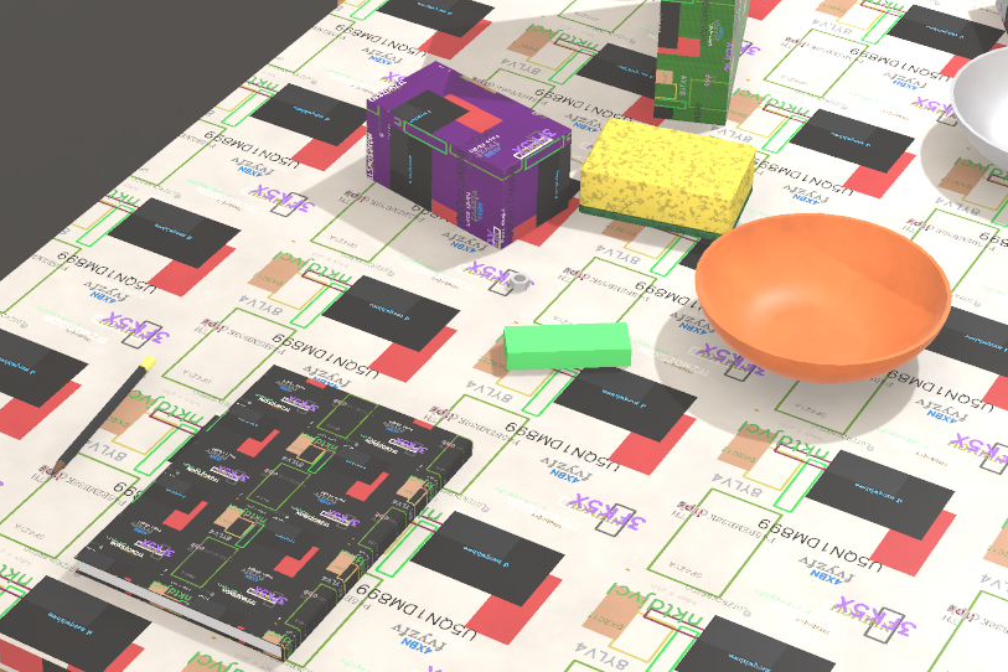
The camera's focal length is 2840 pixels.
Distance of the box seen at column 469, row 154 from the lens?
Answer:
2.04m
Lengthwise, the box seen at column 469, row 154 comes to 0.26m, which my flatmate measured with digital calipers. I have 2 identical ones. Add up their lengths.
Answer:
0.52m
